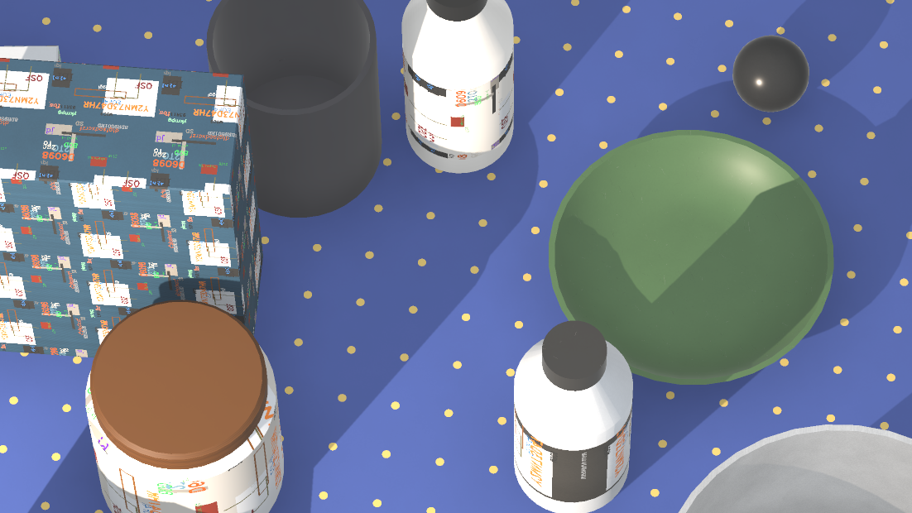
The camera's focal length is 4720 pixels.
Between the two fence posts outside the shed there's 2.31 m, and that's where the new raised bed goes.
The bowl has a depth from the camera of 2.33 m.
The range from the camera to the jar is 2.18 m.
